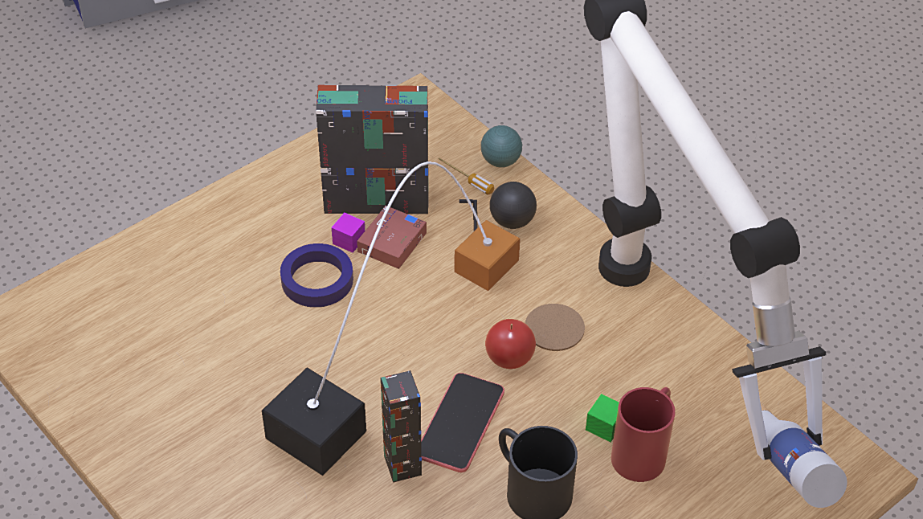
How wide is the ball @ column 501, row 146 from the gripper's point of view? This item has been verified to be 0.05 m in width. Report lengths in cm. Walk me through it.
Physical size = 5.0 cm (as stated)
Answer: 5.0 cm
